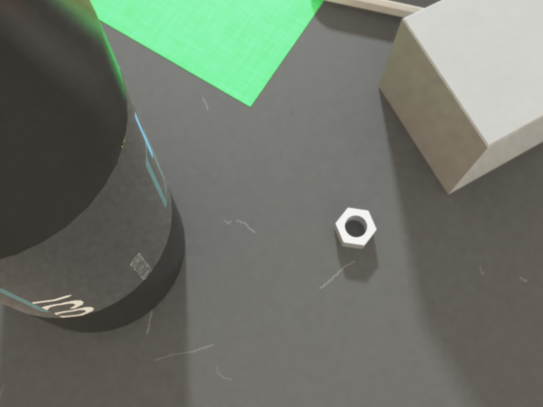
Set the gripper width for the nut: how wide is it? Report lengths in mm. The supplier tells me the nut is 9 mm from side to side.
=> 9 mm
